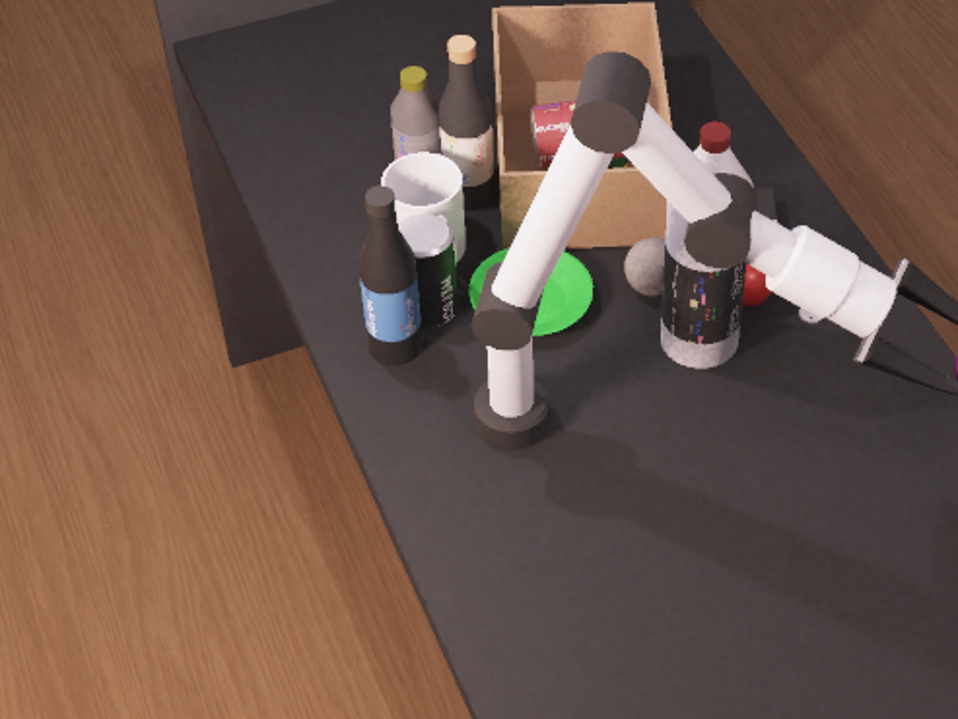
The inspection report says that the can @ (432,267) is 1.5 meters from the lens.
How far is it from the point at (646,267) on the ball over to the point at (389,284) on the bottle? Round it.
0.2 meters.

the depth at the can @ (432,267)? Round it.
1.5 meters.

